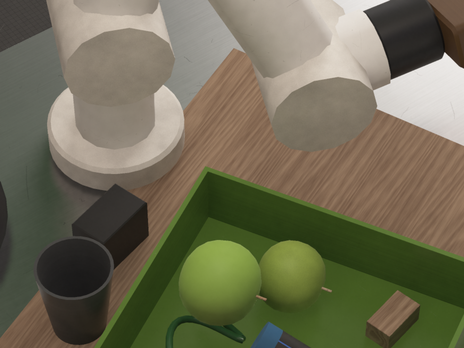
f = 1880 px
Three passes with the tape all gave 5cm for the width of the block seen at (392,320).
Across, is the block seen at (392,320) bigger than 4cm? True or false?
true
